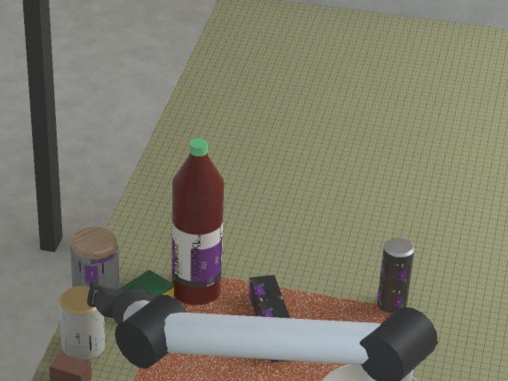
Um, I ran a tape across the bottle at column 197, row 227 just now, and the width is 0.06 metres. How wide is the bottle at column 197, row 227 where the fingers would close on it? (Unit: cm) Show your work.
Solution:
Physical span = 6.0 cm (given)
So the width is 6.0 cm.
